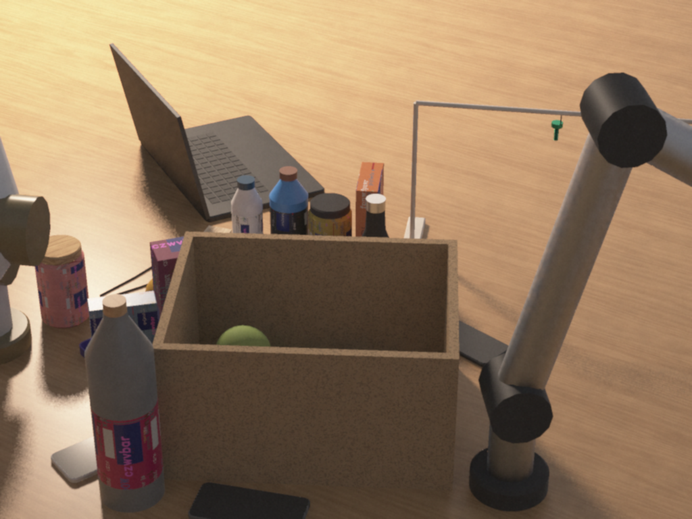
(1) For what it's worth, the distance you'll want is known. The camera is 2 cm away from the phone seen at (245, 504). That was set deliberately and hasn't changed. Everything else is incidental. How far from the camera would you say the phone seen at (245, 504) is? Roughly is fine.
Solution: That 2 cm doesn't fit this picture. I'd estimate 2 m.
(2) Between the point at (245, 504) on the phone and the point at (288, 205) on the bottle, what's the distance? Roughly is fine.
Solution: 0.6 m
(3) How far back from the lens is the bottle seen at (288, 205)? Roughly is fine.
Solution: 2.5 m
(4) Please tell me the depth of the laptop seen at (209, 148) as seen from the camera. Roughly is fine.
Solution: 2.9 m
